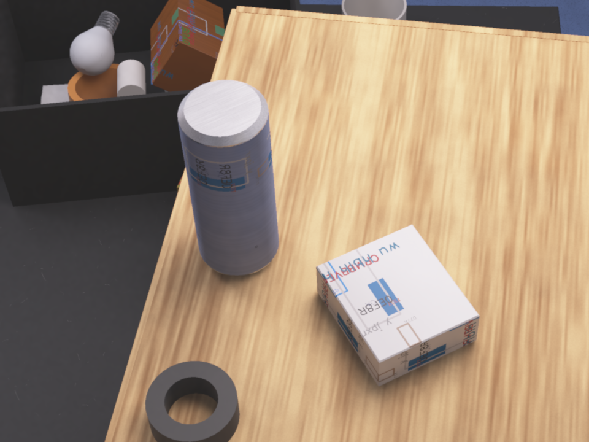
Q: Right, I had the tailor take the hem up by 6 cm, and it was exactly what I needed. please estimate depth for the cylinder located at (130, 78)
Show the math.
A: Physical span ≈ 3.3 cm
Opposite edges: (117, 78), (145, 77)
Span in the image = √((145 - 117)² + (78 - 77)²) = 28 px
Focal length ≈ 1260 px
Distance = focal length · physical span / span in the image = 1260 · 3.3 / 28 = 148.5 cm
